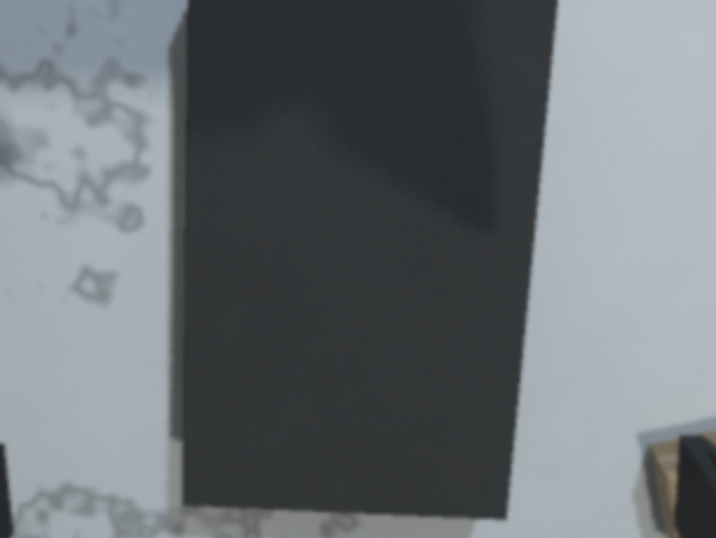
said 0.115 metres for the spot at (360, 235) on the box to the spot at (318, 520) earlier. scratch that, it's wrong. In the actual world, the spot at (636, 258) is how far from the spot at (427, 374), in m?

0.068

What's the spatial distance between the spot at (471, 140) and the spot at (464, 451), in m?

0.082

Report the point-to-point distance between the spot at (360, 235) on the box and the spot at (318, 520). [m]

0.101

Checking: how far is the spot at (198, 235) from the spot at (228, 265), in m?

0.01

